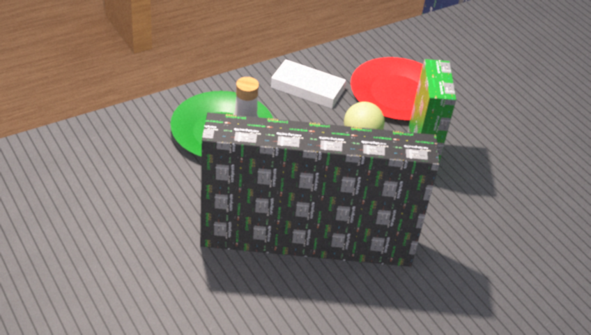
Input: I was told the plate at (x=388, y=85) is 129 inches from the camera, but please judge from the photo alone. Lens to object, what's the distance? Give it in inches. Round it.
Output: 63
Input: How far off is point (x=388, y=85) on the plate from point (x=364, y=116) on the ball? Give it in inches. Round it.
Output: 7
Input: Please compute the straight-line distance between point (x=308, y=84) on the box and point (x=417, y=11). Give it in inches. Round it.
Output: 79
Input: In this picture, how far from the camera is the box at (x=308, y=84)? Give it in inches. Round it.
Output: 61
